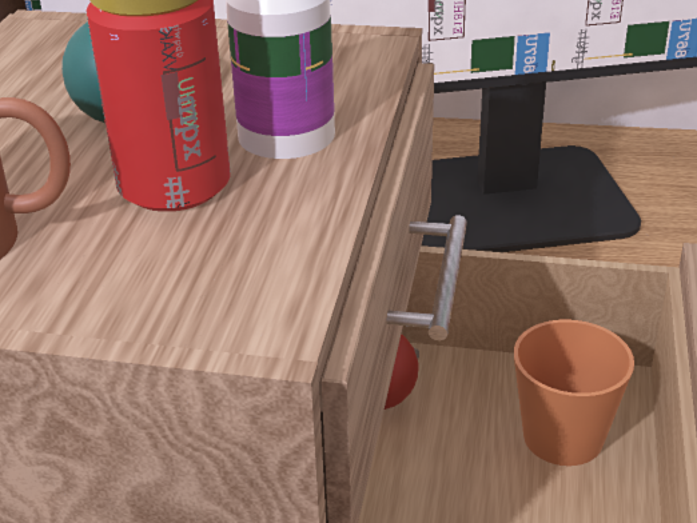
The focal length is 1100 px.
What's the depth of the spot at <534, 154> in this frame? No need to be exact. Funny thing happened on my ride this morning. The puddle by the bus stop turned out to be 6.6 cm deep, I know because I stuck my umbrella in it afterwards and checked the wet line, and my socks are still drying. 109 cm, roughly.
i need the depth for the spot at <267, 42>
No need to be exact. Roughly 59 cm from the viewpoint.
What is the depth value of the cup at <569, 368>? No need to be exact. The cup at <569, 368> sits about 82 cm away.
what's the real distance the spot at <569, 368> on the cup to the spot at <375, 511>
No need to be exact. 18 cm
